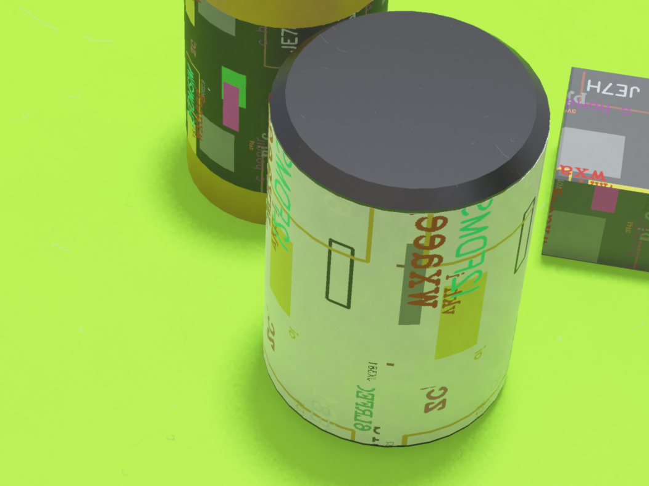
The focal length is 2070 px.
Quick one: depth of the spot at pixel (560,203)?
The camera is 0.63 metres from the spot at pixel (560,203).

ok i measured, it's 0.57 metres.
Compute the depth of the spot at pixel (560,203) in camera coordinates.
It's 0.57 metres away.

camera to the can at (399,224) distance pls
0.47 metres.

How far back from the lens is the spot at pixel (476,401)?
Depth: 0.54 metres.

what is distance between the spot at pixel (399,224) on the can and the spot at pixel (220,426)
I get 0.1 metres.

